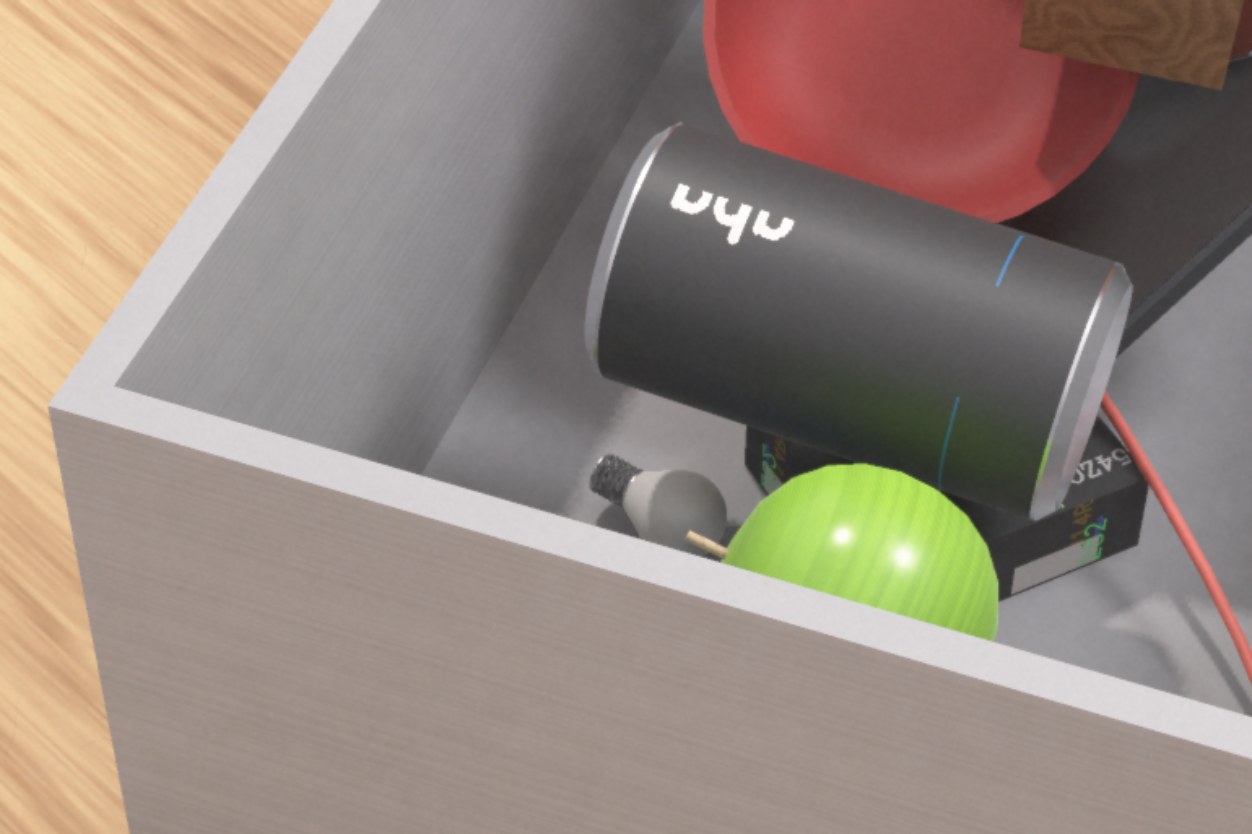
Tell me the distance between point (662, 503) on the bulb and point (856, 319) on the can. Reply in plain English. It's about 0.108 m.
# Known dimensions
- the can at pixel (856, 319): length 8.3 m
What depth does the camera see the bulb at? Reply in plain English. It's roughly 0.848 m from the lens.
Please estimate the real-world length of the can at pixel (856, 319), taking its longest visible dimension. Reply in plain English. That 8.3 m doesn't fit this picture. I'd estimate 0.124 m.
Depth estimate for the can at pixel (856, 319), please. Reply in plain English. Approximately 0.76 m.
